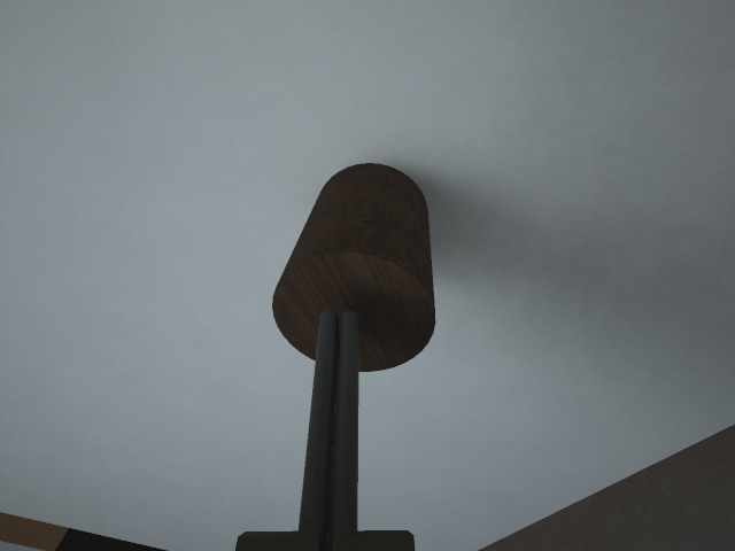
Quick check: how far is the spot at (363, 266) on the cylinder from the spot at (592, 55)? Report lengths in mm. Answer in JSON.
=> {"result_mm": 122}
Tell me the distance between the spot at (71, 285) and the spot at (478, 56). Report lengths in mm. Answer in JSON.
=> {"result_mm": 278}
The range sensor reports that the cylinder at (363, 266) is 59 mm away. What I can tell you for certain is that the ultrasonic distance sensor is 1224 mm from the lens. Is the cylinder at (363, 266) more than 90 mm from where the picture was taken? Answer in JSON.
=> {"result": false}
